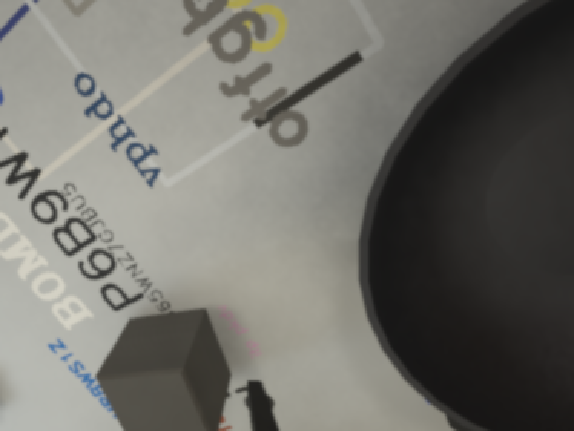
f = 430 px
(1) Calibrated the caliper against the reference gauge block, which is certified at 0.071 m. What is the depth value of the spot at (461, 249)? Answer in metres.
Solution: 0.194
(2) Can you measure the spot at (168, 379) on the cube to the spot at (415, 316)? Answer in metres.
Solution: 0.105
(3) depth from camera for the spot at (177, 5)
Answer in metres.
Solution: 0.162
